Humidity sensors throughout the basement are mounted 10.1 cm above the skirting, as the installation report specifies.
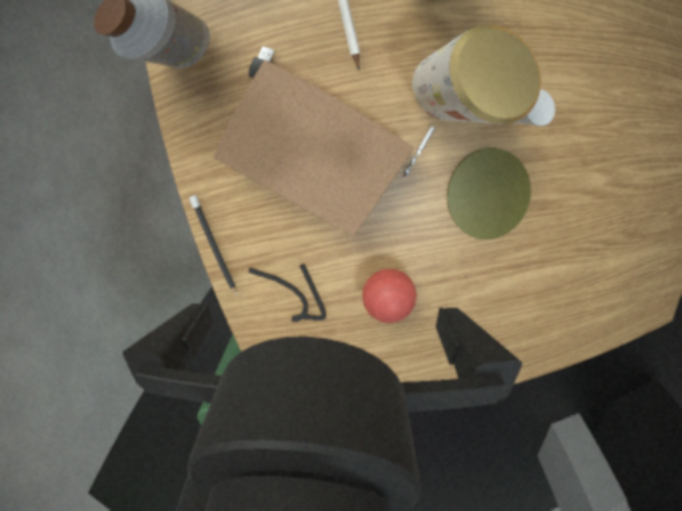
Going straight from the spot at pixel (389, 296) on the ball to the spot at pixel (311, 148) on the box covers 15.2 cm.
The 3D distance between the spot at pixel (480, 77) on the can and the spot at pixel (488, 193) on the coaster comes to 16.8 cm.
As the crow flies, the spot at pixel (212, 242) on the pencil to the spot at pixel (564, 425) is 237.1 cm.
